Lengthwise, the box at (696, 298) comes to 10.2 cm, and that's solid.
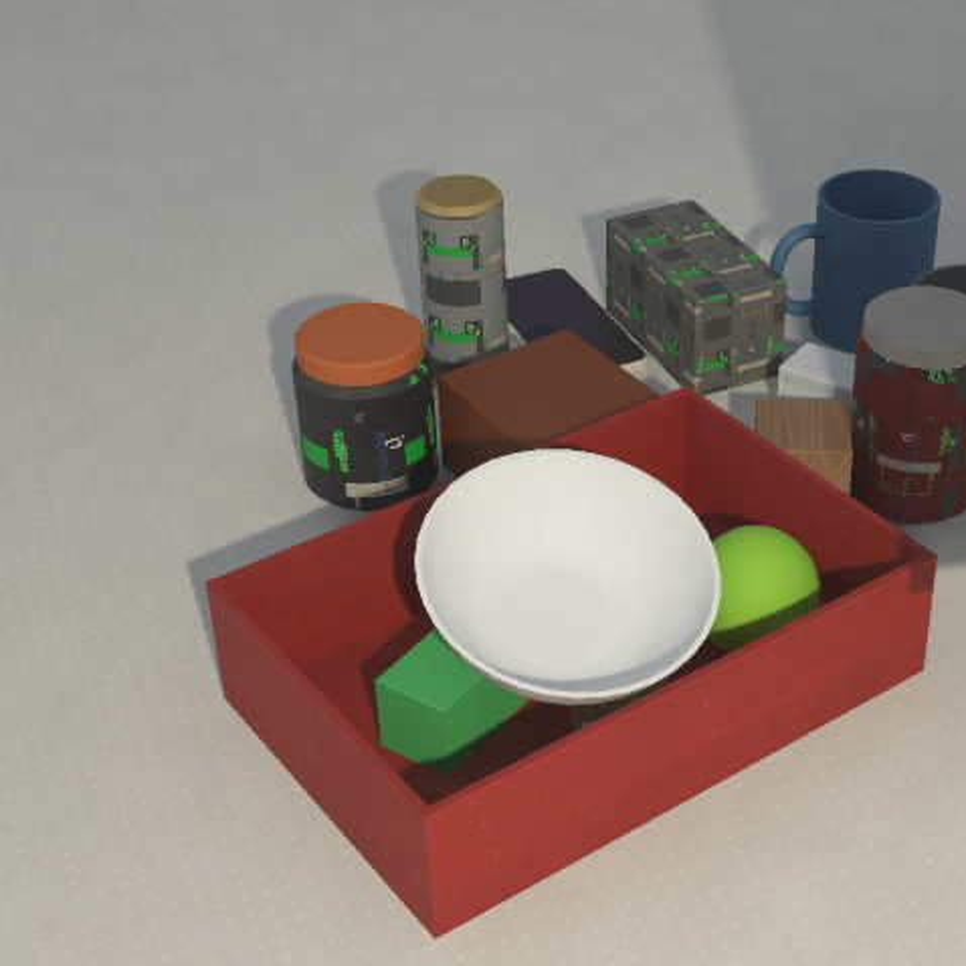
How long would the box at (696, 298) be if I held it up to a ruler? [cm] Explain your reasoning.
Real size ≈ 10.2 cm (your figure)
No estimate is needed, so the answer is 10.2 cm.
